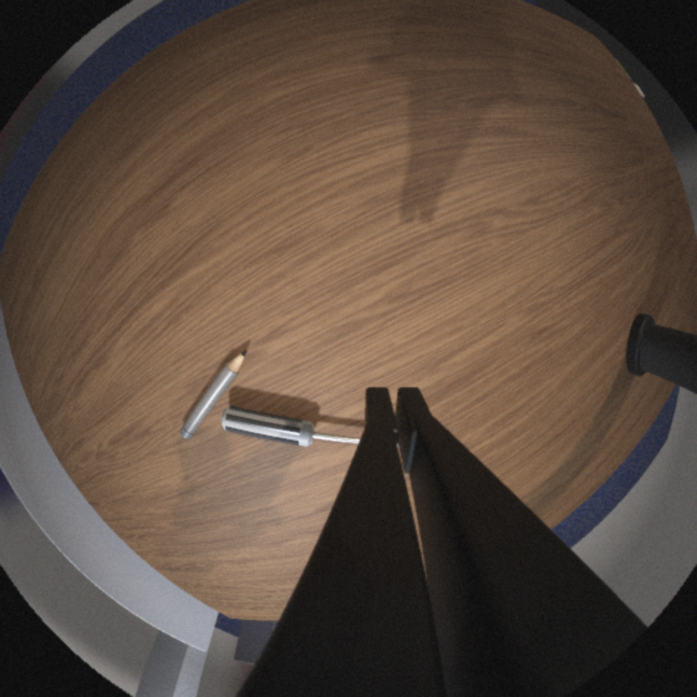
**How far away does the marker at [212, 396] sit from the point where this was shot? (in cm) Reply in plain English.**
17.3 cm from the camera.

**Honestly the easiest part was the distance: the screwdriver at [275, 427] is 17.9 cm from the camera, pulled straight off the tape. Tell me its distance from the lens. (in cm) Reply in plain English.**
You said it's 17.9 cm.

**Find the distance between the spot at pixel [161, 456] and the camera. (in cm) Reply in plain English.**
The camera is 20.6 cm from the spot at pixel [161, 456].

